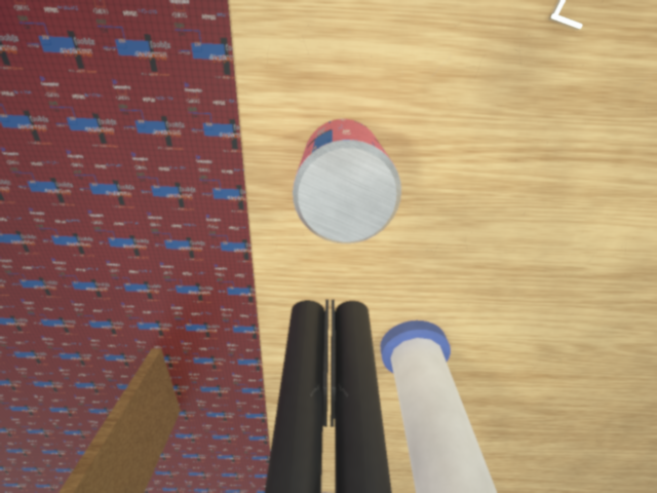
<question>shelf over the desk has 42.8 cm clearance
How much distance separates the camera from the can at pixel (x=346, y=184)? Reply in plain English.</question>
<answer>It's roughly 20.6 cm from the lens.</answer>
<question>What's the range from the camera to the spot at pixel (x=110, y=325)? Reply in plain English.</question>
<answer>About 160 cm.</answer>
